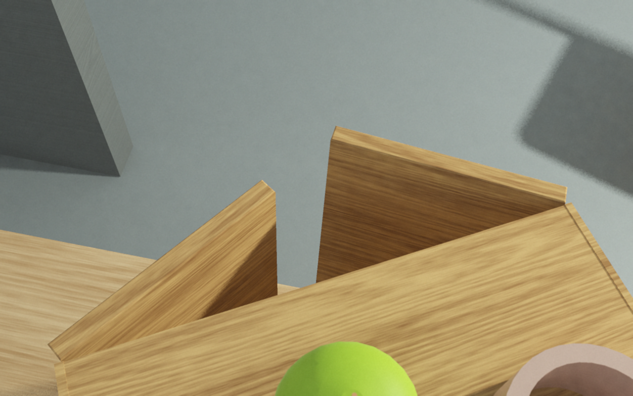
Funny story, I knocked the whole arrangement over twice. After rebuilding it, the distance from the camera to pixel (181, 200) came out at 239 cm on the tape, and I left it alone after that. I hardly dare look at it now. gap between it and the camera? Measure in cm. 239 cm.
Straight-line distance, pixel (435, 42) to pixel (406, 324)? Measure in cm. Approximately 250 cm.
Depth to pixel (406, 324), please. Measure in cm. Approximately 53.7 cm.
